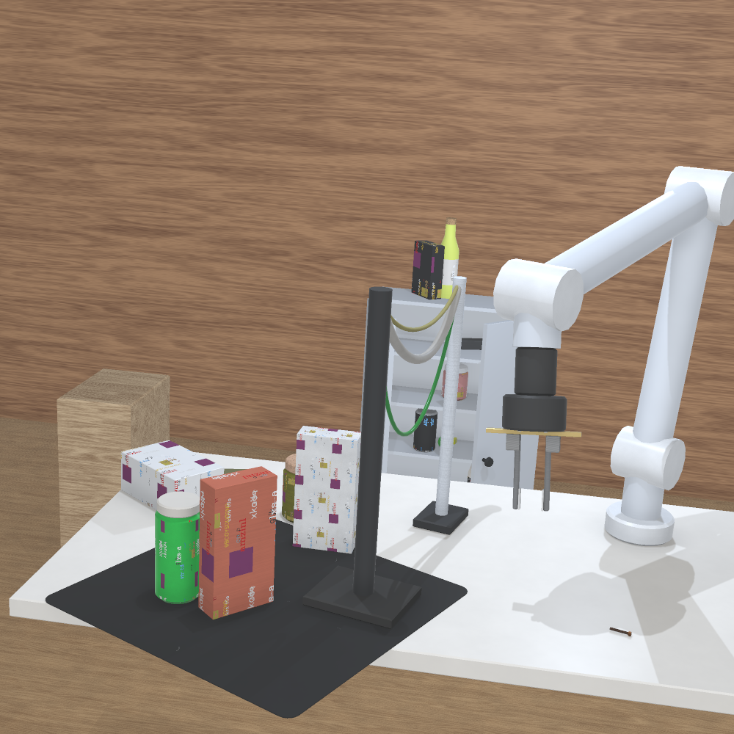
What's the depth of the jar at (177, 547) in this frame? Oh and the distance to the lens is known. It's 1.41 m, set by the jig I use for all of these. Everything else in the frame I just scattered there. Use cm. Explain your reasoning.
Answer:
Distance from the camera ≈ 141.0 cm (from the question)
No estimate is needed, so the answer is 141.0 cm.
